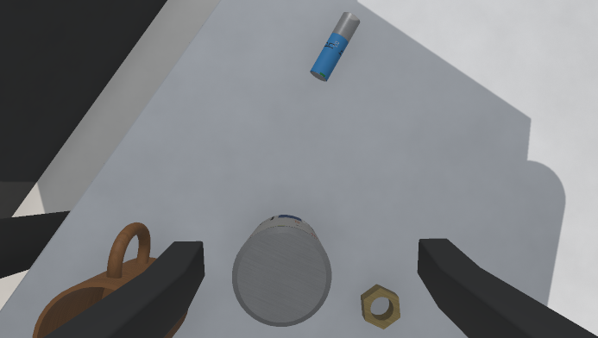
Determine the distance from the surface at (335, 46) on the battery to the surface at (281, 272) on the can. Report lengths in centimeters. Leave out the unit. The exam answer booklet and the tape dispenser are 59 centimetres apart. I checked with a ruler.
21.6
